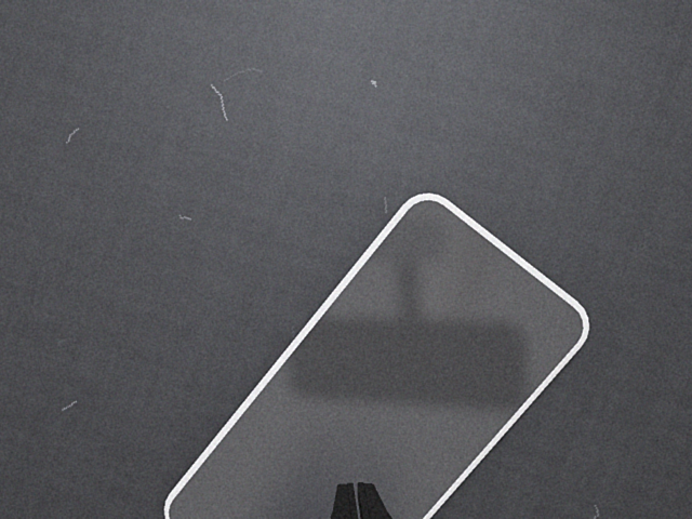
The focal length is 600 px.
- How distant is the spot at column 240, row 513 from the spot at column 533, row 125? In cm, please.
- About 16 cm apart.
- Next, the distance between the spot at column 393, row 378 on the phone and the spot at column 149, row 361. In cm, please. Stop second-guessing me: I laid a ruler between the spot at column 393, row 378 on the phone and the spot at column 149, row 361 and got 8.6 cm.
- It comes to 8.6 cm.
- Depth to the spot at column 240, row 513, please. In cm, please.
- The depth is 20.1 cm.
